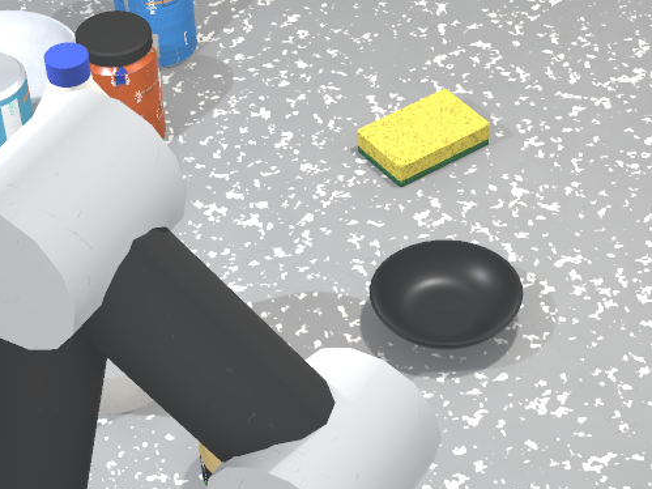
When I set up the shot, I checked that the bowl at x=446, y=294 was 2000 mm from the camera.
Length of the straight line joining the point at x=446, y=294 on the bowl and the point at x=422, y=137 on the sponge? I get 234 mm.
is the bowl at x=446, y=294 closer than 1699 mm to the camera Nope.
